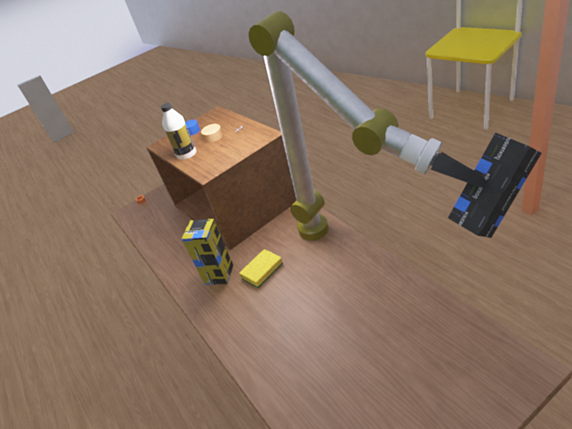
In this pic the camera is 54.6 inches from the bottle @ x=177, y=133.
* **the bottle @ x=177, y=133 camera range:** 54.6 inches
